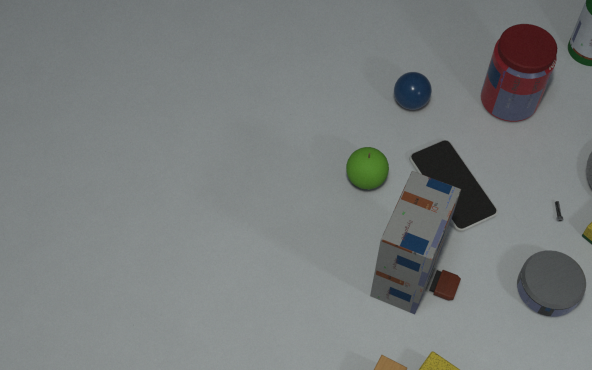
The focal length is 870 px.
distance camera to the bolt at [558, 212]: 49 inches
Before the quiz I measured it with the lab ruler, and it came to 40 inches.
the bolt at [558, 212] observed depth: 40 inches
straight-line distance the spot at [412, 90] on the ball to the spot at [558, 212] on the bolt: 9 inches
